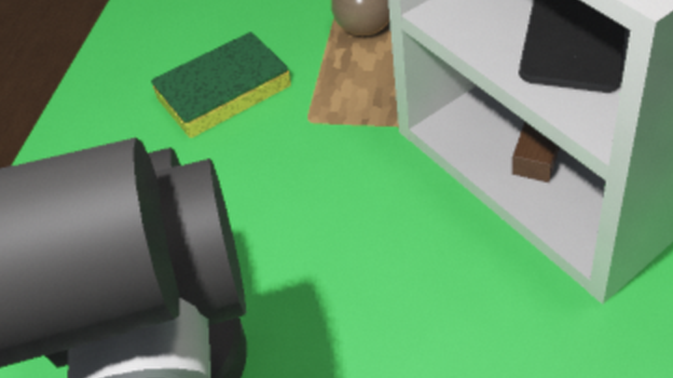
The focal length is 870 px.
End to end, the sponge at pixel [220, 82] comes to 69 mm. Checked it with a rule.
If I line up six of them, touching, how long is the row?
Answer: 414 mm.
